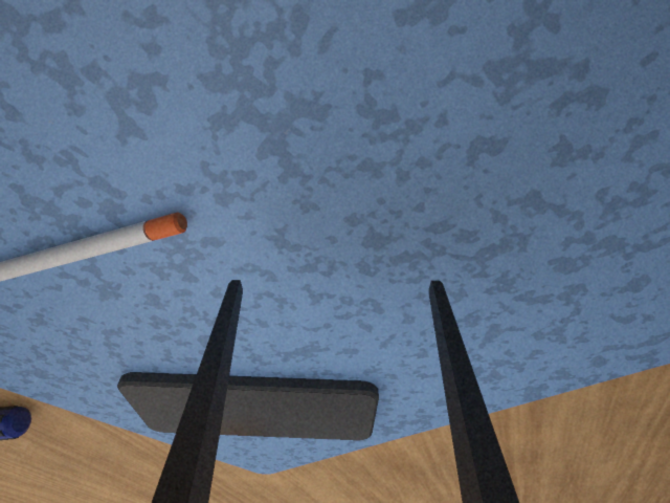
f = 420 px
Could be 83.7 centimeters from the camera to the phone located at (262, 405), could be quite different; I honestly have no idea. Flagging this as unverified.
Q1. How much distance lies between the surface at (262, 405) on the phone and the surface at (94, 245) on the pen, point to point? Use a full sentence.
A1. The straight-line distance between the surface at (262, 405) on the phone and the surface at (94, 245) on the pen is 14 centimeters.

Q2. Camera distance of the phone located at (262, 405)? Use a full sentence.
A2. Along the camera's viewing axis, the phone located at (262, 405) is 25 centimeters out.

